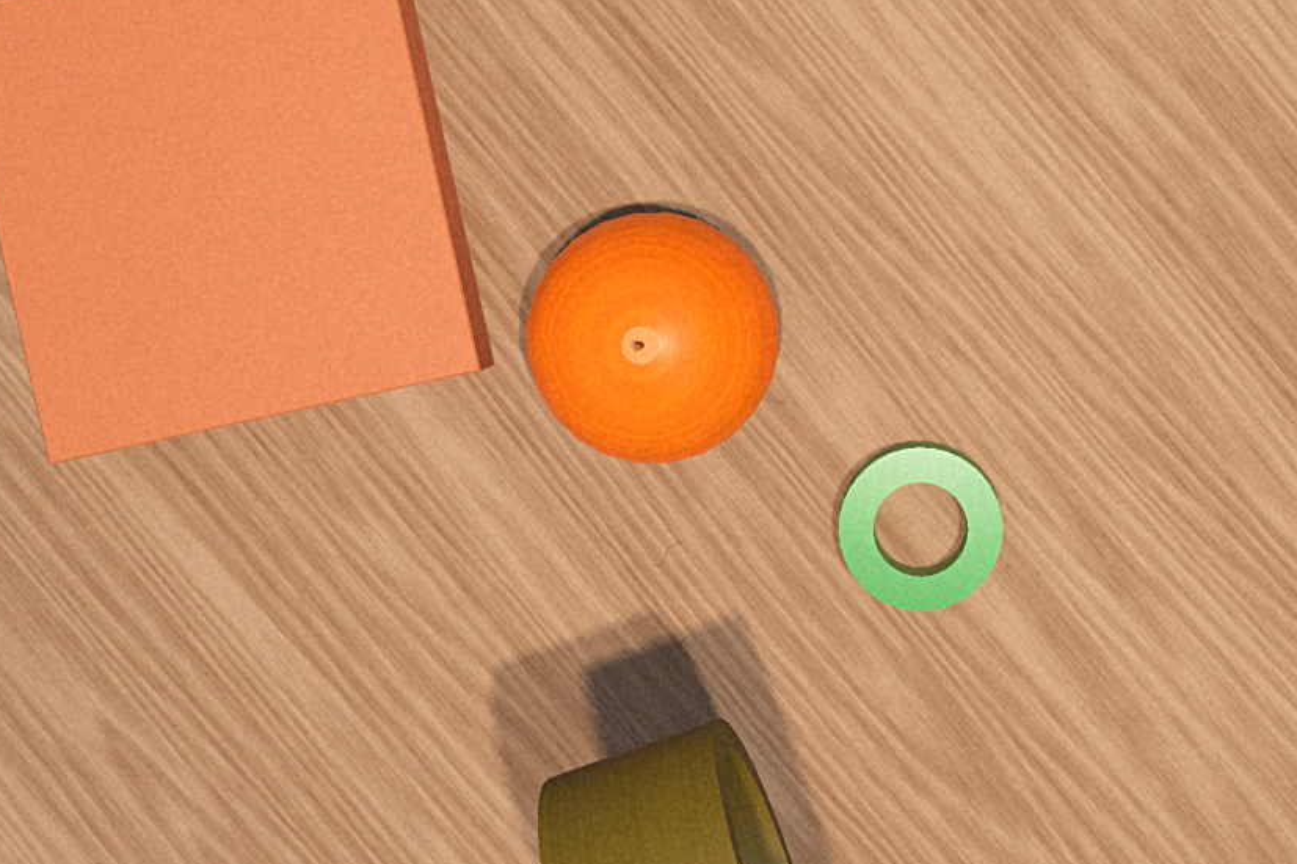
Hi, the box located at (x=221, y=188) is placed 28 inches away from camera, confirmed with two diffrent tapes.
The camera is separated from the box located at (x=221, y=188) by 28 inches.
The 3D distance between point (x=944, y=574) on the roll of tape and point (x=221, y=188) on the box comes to 10 inches.
